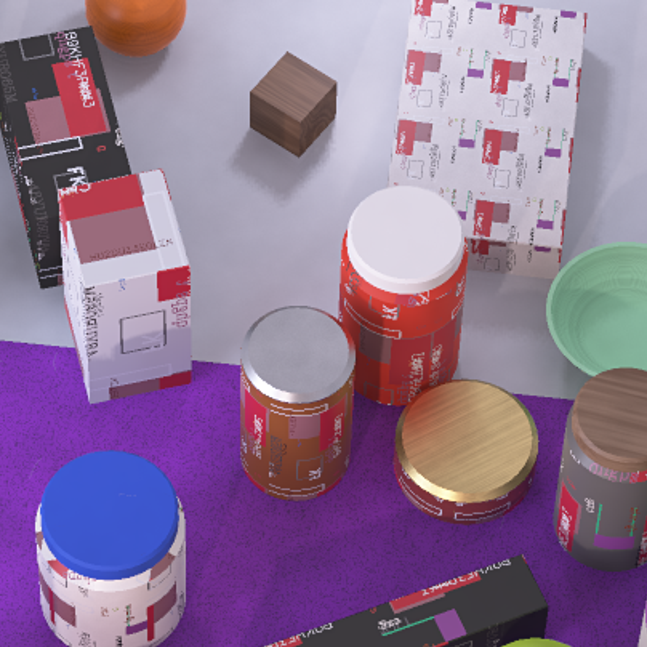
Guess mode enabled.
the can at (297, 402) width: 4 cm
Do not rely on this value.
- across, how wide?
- 6 cm
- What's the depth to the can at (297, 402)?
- 237 cm
